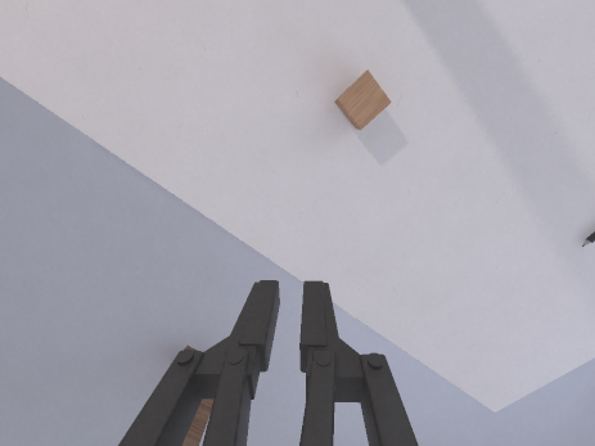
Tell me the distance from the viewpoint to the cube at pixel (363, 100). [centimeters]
About 22.2 cm
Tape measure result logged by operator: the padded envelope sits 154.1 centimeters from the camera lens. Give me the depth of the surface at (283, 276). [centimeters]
About 139.4 cm
